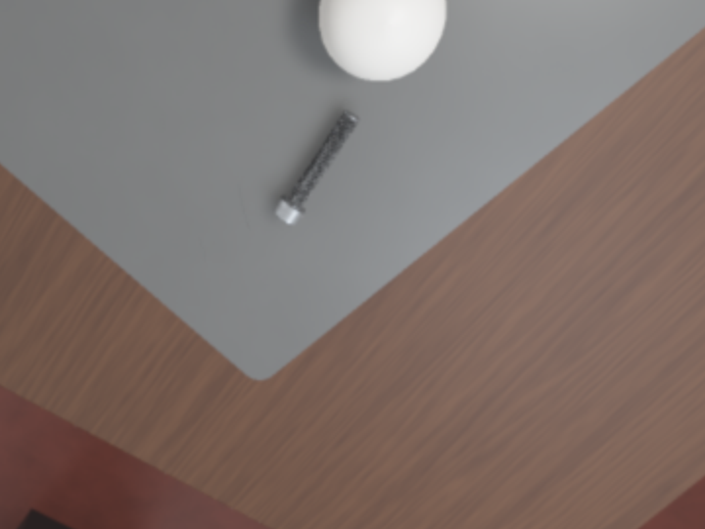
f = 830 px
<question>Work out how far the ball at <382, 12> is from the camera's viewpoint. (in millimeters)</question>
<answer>365</answer>
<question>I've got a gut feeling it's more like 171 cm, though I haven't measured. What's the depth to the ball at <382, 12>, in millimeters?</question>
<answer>365</answer>
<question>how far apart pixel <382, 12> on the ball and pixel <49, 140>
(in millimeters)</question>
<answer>189</answer>
